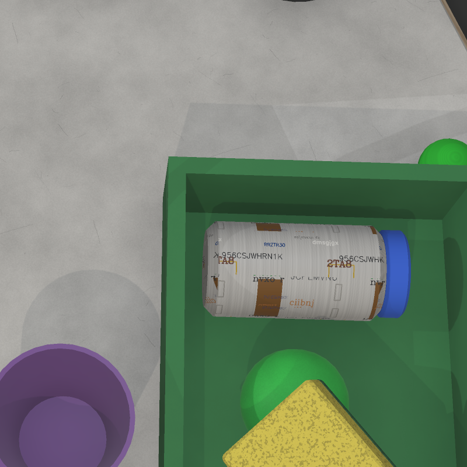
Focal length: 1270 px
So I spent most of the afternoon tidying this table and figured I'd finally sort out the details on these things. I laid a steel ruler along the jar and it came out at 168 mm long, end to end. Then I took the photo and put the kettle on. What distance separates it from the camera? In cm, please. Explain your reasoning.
True size ≈ 16.8 cm (your figure)
Edge pixels: (202, 268), (410, 274)
Apparent size = √((410 − 202)² + (274 − 268)²) = 208 px
Depth = focal length × true size ÷ apparent size = 1270 × 16.8 ÷ 208 = 102.6 cm
